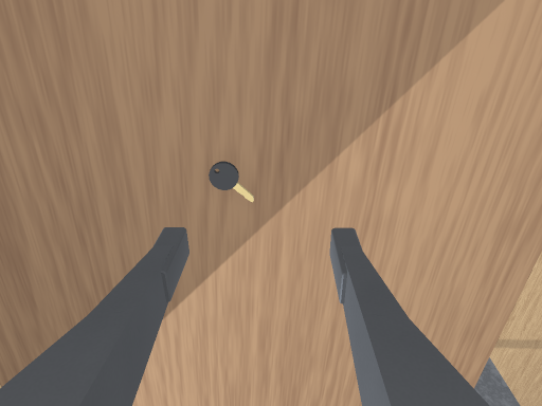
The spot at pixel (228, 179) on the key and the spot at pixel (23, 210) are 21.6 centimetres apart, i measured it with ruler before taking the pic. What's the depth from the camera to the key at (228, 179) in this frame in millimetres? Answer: 345 mm.
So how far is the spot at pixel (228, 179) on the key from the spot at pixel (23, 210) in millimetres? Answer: 216 mm.
